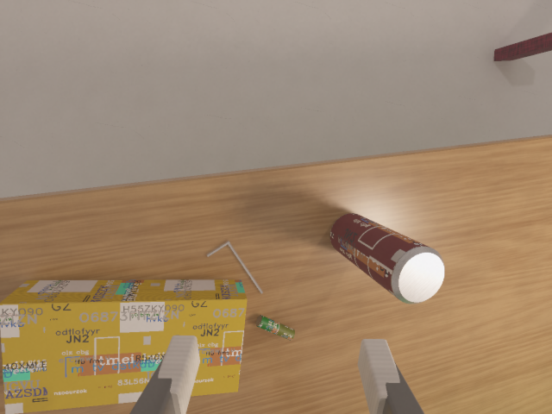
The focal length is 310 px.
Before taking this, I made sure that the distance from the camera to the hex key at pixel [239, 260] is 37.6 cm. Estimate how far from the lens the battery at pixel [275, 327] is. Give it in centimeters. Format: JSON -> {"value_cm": 39.6}
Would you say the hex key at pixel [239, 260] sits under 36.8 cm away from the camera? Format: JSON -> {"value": false}
